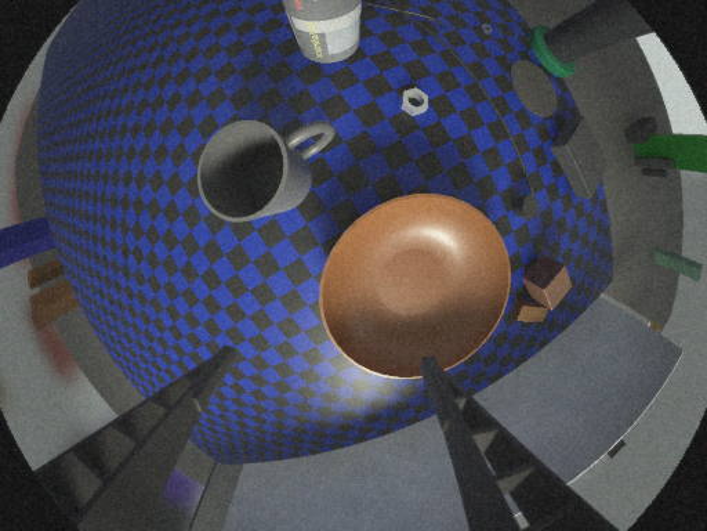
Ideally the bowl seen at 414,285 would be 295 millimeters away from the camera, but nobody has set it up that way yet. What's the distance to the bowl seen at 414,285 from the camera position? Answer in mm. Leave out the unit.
256
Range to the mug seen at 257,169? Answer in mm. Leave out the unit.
219
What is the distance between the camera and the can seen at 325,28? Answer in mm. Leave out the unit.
125
